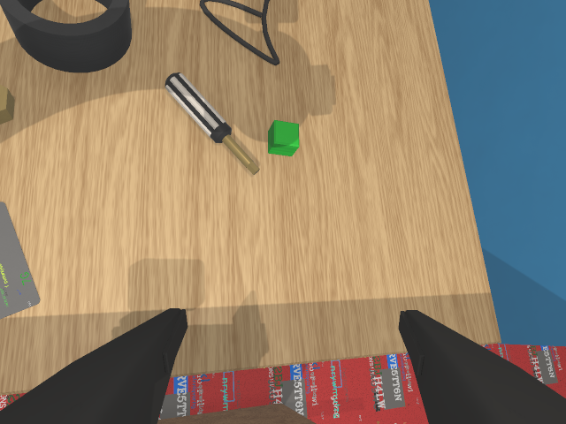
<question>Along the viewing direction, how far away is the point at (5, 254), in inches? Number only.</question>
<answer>11.3</answer>
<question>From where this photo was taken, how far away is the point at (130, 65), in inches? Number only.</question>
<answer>14.2</answer>
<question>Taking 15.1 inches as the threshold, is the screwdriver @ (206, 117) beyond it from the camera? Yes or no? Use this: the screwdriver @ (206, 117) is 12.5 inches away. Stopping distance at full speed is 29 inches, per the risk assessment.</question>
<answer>No</answer>
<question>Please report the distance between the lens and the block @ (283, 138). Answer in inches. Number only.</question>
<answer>13</answer>
